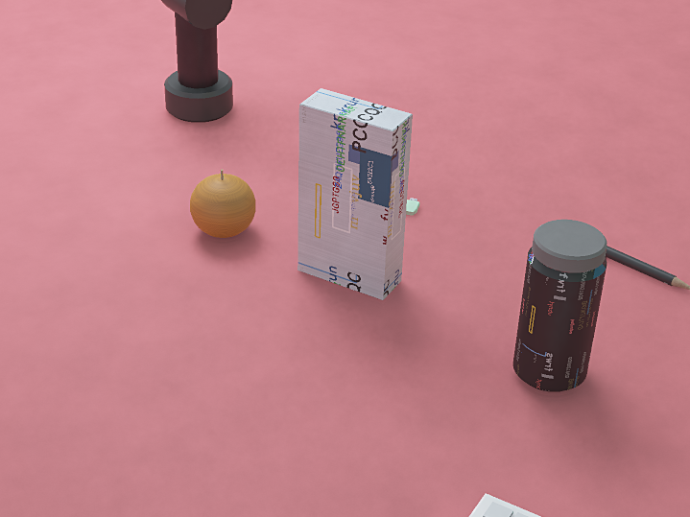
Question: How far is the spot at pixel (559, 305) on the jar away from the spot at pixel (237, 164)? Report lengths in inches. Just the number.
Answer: 18

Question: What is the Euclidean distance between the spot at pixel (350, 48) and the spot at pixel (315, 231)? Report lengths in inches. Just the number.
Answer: 19.4

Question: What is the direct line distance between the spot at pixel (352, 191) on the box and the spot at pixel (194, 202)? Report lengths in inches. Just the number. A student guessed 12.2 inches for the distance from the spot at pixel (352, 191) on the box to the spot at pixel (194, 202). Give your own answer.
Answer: 6.8

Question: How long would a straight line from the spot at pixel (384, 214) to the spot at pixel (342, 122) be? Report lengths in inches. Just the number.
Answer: 3.4

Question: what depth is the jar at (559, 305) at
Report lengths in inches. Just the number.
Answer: 37.2

